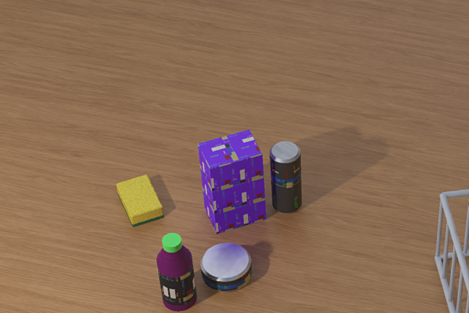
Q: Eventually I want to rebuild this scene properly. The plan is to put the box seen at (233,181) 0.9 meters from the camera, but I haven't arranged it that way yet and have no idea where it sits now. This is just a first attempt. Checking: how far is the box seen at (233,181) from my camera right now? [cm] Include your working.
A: Physical size ≈ 10.6 cm
Edge pixels: (202, 185), (263, 178)
Size in pixels = √((263 − 202)² + (185 − 178)²) = 61 px
Focal length ≈ 1260 px
Depth = focal length × physical size / size in pixels = 1260 × 10.6 / 61 = 219.0 cm
